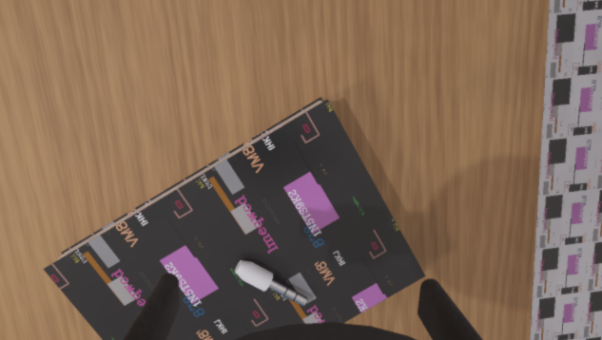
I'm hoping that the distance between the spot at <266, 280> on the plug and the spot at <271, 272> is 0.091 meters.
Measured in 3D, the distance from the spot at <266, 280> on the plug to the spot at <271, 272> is 0.012 meters.
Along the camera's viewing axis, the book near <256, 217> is 0.247 meters out.
